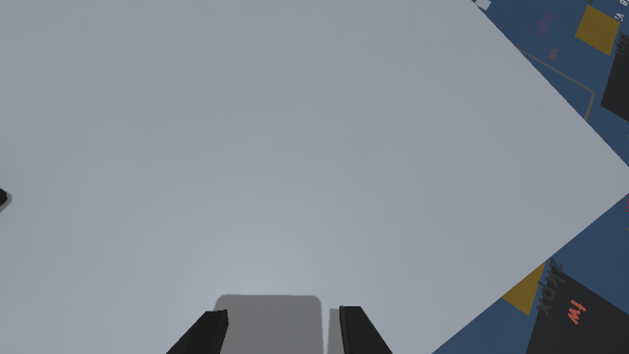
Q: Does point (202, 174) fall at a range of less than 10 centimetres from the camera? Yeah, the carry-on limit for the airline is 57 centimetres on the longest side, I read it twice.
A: no
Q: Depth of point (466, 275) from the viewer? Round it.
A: It's roughly 15 centimetres from the lens.
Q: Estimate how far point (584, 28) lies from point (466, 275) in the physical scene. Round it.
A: Just about 22 centimetres.
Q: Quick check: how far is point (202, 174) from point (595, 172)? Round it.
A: approx 21 centimetres
